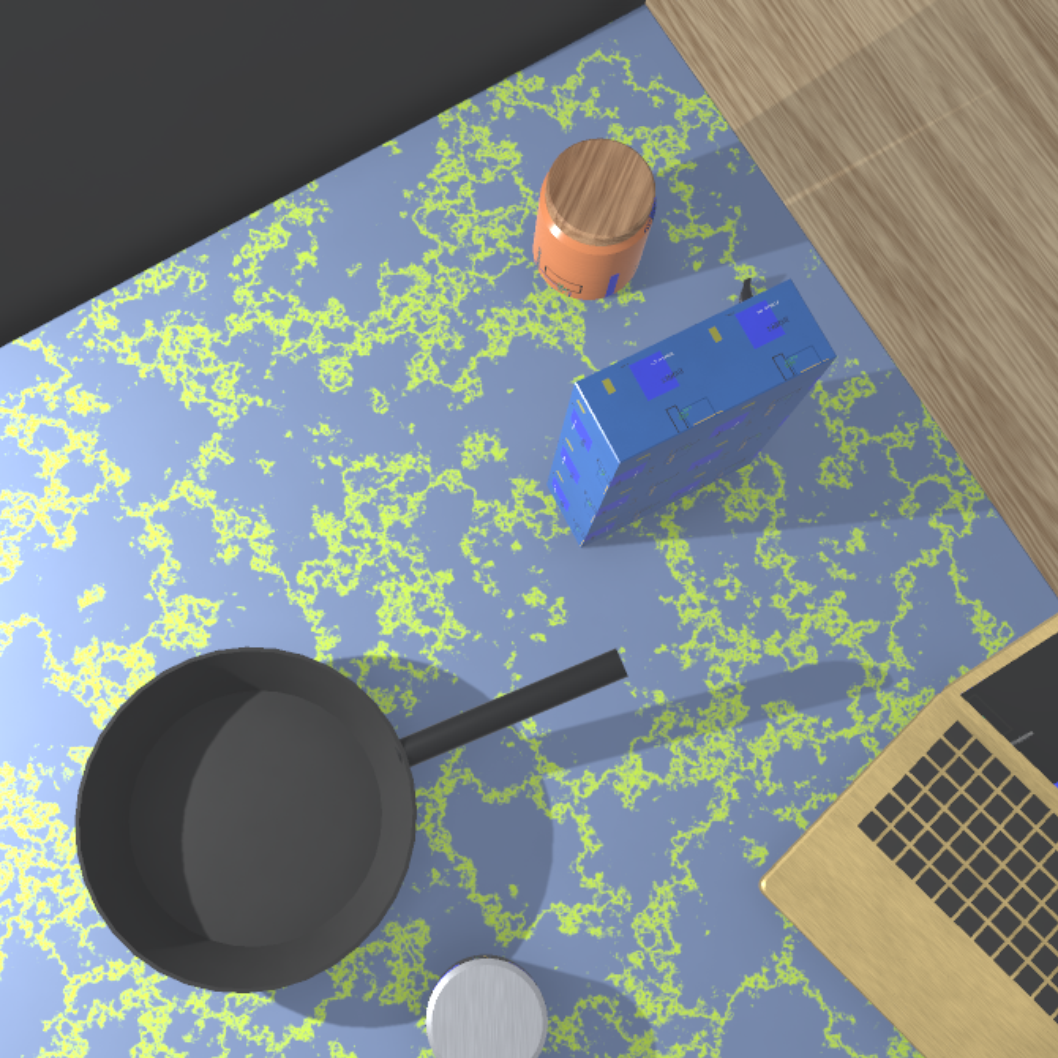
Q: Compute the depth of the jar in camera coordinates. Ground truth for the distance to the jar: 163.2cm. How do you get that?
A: Distance = 163.2 cm (your figure)
So the depth is 163.2 cm.
